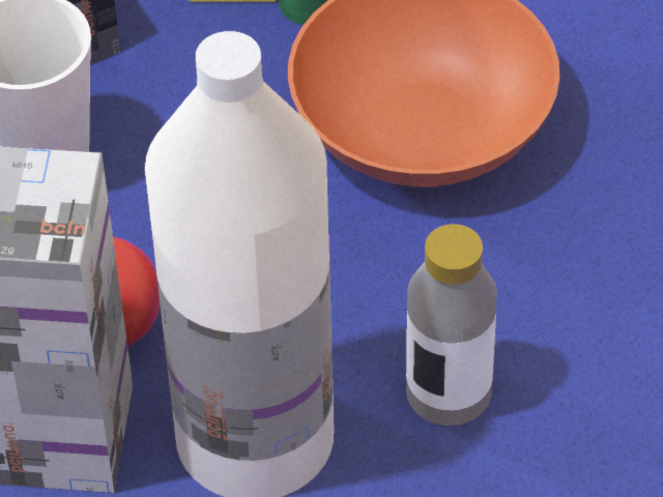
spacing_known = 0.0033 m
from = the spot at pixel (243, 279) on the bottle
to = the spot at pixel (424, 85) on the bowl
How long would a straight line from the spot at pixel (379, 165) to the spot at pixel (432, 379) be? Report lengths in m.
about 0.15 m
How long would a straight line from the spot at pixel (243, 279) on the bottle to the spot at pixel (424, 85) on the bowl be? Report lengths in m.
That 0.0033 m doesn't fit this picture. I'd estimate 0.37 m.
